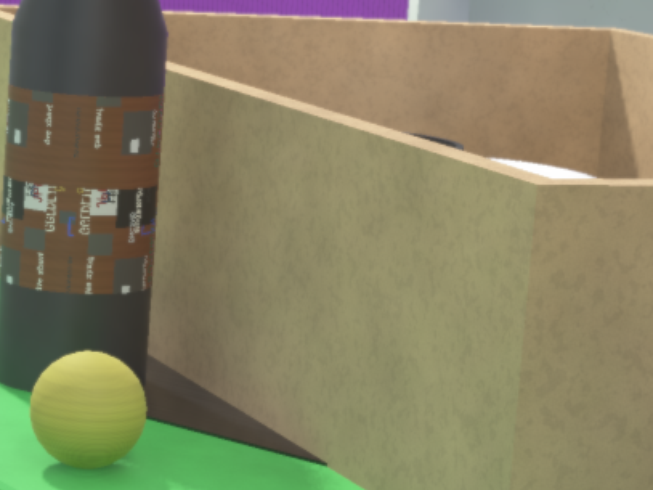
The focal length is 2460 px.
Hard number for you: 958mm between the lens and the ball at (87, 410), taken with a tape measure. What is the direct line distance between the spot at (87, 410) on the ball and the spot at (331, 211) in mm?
135mm
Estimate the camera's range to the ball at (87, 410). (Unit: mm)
958mm
